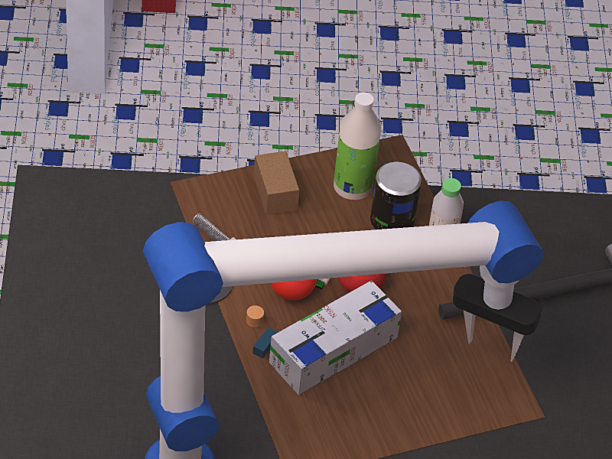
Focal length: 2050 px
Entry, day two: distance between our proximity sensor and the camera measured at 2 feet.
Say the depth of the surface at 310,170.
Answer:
Approximately 11.4 feet
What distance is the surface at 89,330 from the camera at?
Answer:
Approximately 10.6 feet
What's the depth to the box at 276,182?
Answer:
Approximately 11.1 feet
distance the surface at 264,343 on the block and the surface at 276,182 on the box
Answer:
Approximately 1 foot
